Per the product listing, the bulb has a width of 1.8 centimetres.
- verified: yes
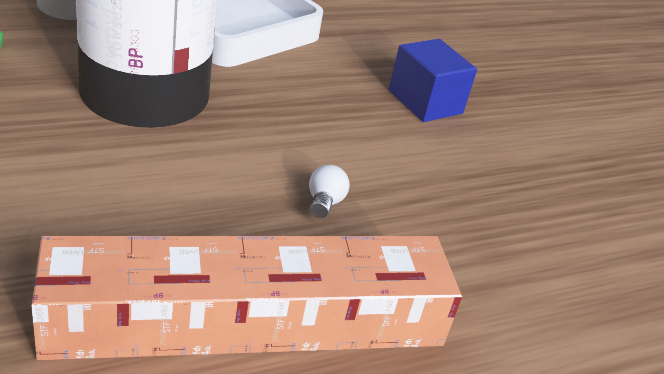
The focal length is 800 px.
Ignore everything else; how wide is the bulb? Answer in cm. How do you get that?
True span = 1.8 cm, as given
There's nothing to calculate: the width is 1.8 cm.
